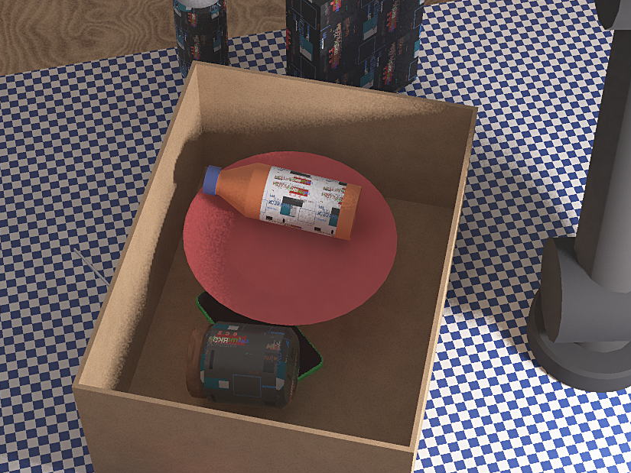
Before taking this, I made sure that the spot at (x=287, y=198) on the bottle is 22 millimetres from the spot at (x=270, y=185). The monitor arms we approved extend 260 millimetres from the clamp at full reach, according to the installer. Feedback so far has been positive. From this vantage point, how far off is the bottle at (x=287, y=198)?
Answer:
1332 millimetres.
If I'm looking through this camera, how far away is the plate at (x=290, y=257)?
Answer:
1358 millimetres.
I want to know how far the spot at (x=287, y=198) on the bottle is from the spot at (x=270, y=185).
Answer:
22 millimetres.
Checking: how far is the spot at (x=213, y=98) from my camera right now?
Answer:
1423 millimetres.
